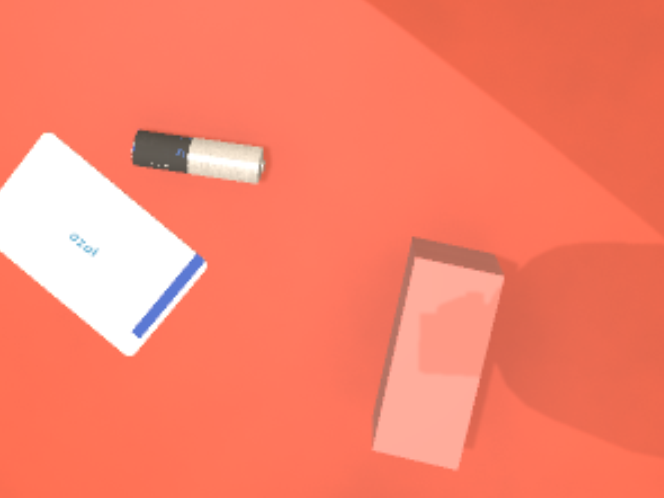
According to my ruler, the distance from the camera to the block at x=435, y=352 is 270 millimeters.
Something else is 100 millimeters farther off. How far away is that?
370 millimeters
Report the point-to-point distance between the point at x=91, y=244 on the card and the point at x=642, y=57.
173 millimeters
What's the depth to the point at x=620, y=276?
285 millimeters
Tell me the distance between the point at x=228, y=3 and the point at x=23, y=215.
93 millimeters
